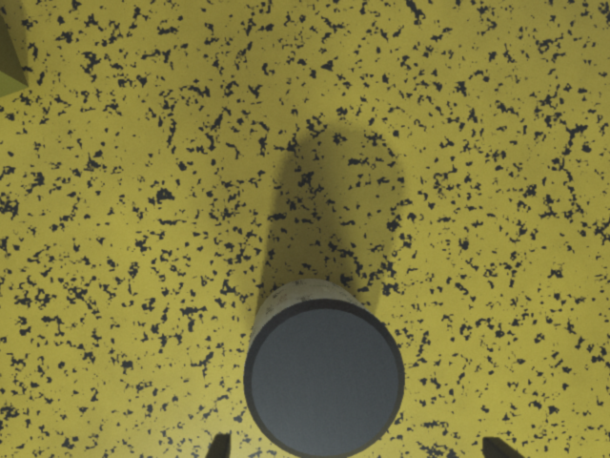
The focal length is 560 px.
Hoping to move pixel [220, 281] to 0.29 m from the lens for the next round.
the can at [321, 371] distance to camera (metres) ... 0.25
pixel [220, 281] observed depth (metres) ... 0.36
